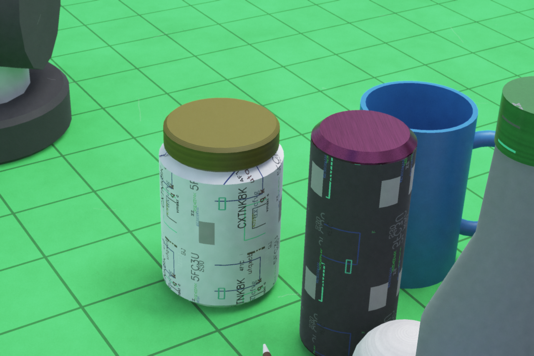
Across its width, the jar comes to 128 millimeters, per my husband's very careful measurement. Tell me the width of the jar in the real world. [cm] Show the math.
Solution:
True size = 12.8 cm, as given
Answer: 12.8 cm
